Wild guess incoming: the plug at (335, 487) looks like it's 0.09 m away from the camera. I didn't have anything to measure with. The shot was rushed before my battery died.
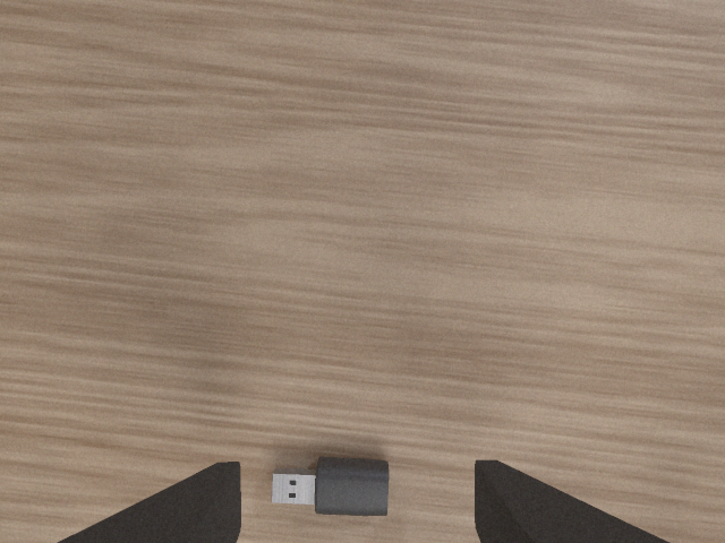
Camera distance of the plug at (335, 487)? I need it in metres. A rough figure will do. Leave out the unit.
0.15
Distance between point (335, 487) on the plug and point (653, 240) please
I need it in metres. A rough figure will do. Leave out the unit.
0.11
